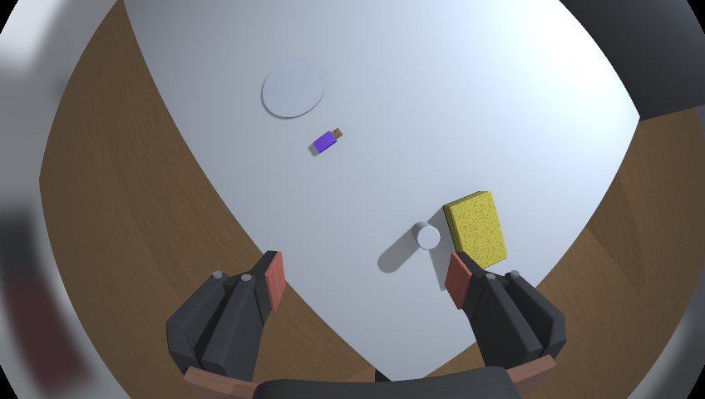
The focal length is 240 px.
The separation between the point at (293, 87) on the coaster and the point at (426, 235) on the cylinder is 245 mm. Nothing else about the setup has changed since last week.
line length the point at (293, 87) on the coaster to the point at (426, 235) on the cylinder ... 245 mm
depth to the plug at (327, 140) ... 284 mm
